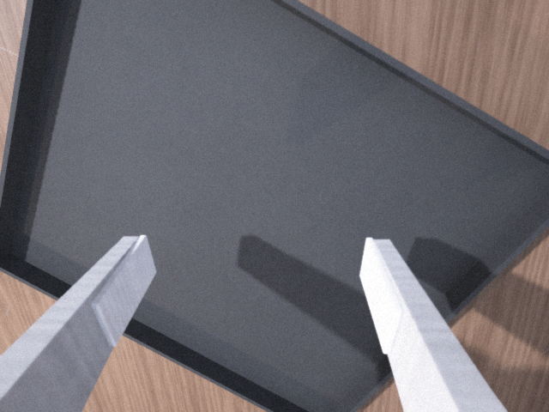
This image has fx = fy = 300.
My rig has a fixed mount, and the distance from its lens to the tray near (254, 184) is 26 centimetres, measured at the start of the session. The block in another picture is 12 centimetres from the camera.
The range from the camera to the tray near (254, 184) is 26 centimetres.
